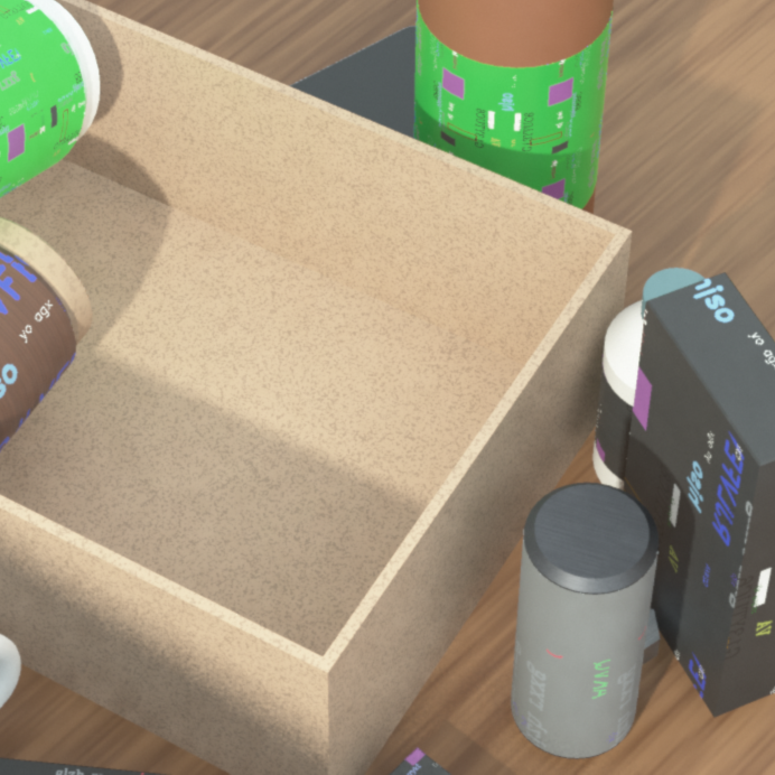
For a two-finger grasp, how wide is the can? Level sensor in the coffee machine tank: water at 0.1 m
Approximately 0.051 m.
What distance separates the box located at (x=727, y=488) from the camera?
Approximately 1.128 m.
